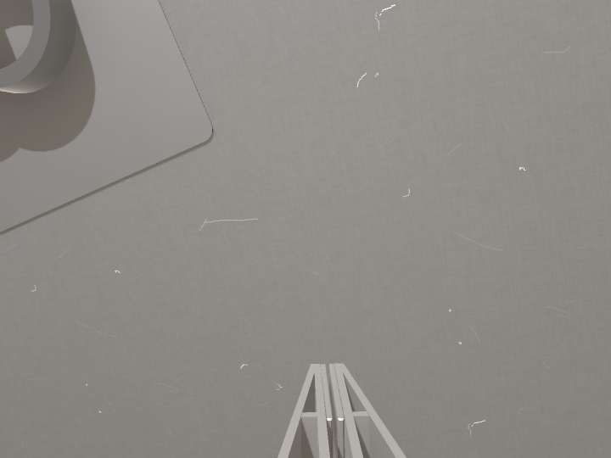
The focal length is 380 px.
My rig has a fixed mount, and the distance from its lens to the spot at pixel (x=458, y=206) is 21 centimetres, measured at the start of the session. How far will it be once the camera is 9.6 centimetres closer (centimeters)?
11.4

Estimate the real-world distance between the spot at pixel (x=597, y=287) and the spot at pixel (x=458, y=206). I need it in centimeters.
8.9

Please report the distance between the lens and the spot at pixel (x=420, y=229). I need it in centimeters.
21.5

